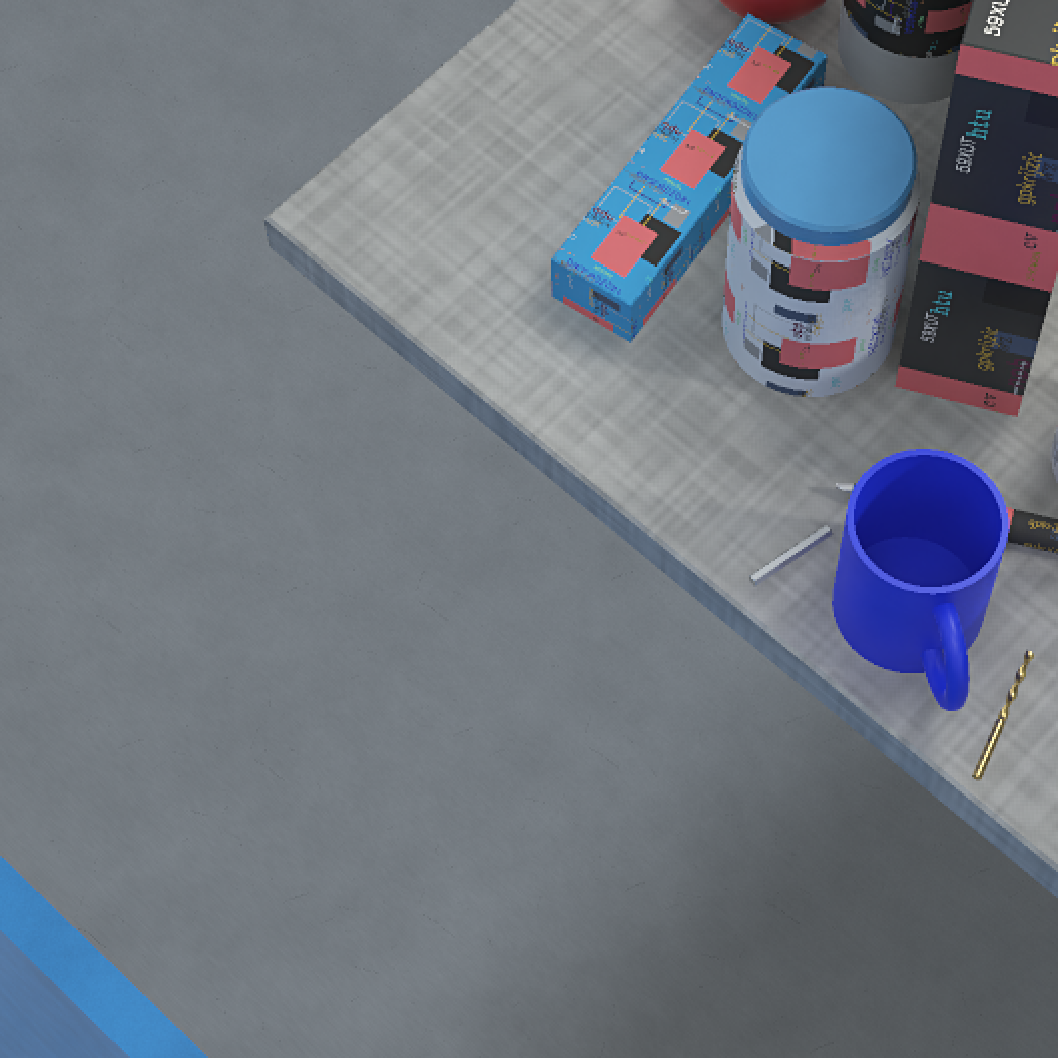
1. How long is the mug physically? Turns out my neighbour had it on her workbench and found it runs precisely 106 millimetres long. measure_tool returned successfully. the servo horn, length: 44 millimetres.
106 millimetres
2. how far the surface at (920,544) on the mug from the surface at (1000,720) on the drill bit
94 millimetres
